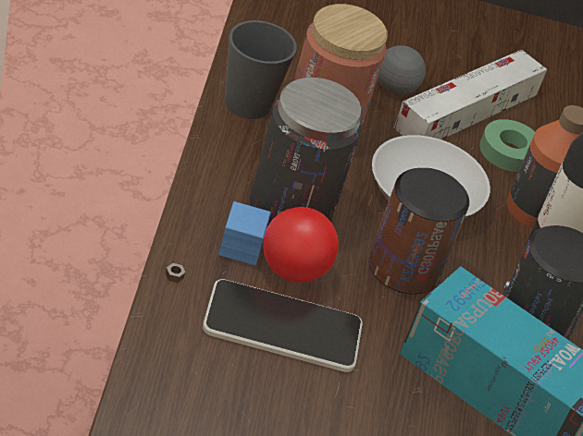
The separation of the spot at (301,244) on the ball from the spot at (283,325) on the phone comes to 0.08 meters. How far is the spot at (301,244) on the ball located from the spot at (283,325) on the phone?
It's 0.08 meters.
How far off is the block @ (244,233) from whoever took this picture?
That's 1.48 meters.
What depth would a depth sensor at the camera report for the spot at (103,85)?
The depth is 3.07 meters.
